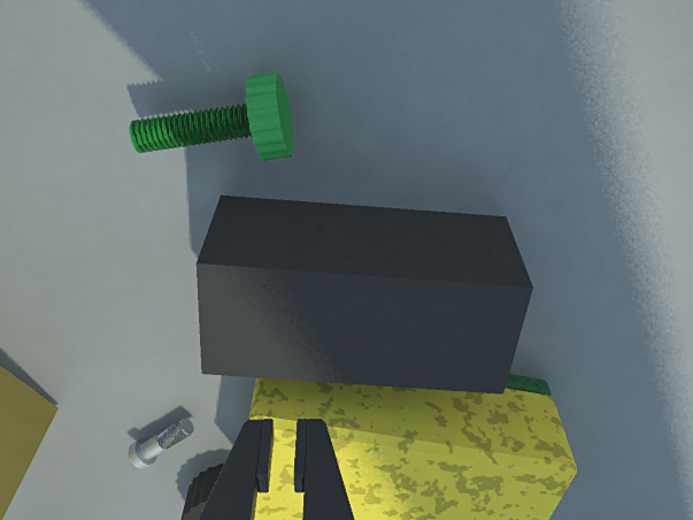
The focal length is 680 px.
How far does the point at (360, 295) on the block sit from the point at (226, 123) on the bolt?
~50 millimetres
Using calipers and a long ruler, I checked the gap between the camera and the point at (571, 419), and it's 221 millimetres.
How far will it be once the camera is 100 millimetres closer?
121 millimetres
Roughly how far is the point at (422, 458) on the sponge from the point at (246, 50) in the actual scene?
~112 millimetres
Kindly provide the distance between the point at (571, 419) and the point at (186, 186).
~142 millimetres
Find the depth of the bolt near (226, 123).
~154 millimetres
